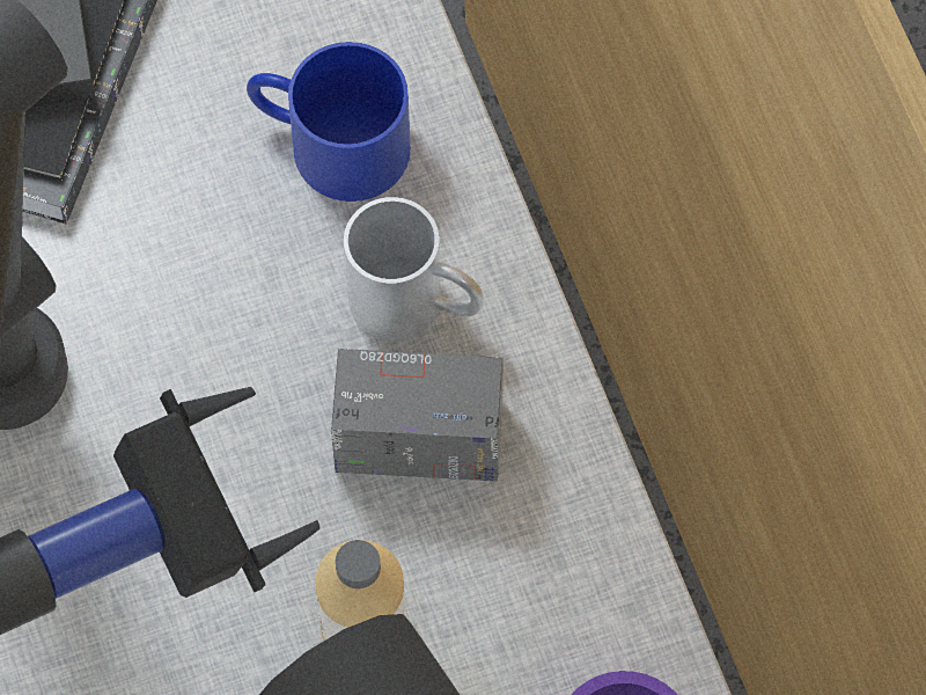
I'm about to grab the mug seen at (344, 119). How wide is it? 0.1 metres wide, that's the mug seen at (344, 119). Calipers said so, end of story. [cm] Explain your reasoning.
True size = 10.0 cm (from the question)
Answer: 10.0 cm
